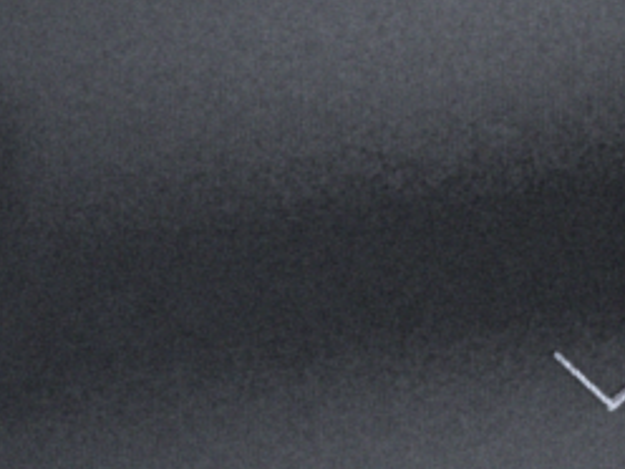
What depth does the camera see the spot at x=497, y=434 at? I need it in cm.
22 centimetres

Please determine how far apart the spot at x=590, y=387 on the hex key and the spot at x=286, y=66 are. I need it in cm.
16 centimetres

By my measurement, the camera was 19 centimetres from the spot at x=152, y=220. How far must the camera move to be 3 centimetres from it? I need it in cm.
16 centimetres

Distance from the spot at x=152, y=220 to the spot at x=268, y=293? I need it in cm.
5 centimetres

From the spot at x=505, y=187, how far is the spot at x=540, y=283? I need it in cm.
4 centimetres

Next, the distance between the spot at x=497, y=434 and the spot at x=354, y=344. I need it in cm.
7 centimetres

